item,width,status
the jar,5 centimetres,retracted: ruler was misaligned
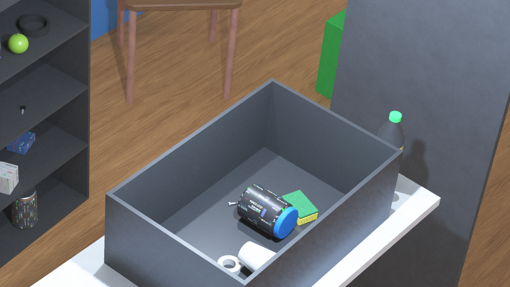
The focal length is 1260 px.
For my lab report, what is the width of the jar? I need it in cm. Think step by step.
Depth: about 302.7 cm
Endpoints: (257, 227), (277, 195)
Apparent size = sqrt((277 - 257)^2 + (227 - 195)^2) = 38 px
Actual size = depth * apparent size / focal length = 302.7 * 38 / 1260 = 9.1 cm
